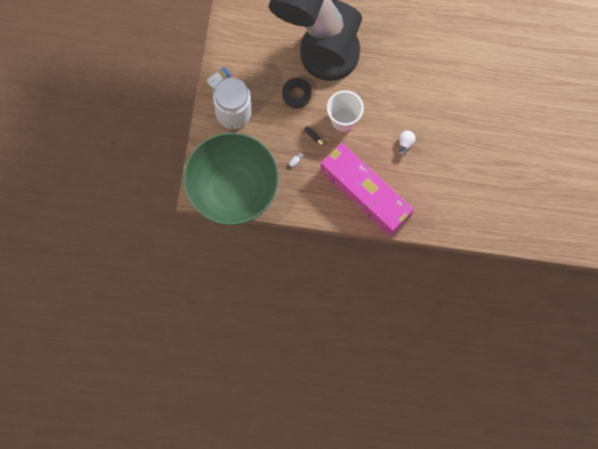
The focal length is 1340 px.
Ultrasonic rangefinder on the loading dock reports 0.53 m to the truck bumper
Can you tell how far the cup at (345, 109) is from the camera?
approx. 2.85 m

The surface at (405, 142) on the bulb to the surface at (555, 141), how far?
approx. 0.32 m

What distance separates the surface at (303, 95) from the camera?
approx. 2.84 m

